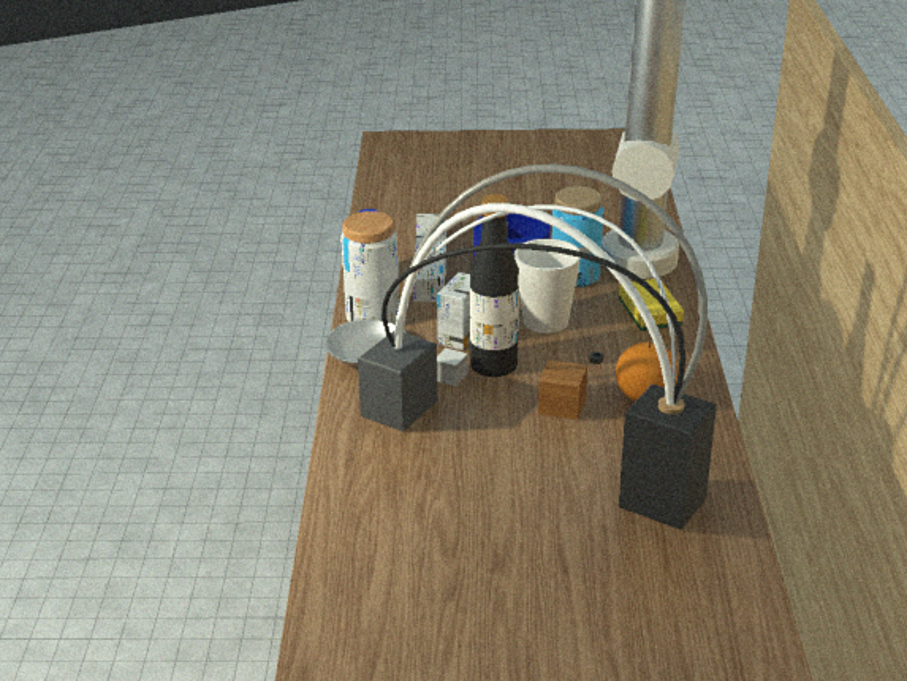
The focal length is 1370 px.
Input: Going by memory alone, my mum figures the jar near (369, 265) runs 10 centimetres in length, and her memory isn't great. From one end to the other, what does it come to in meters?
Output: 0.14 meters
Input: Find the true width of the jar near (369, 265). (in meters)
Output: 0.07 meters
